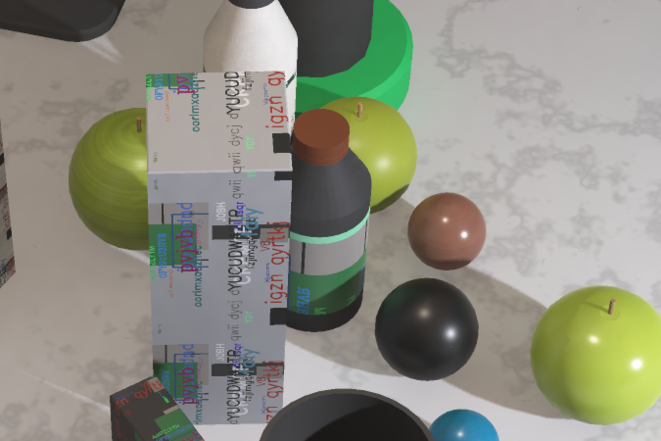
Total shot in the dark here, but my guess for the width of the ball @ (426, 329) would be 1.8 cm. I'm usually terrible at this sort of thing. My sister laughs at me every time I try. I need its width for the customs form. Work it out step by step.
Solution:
Depth ≈ 118.2 cm
Opposite edges: (375, 329), (478, 329)
Apparent size = 478 − 375 = 103 px
Focal length ≈ 2180 px
Physical size = depth × apparent size ÷ focal length = 118.2 × 103 ÷ 2180 = 5.6 cm
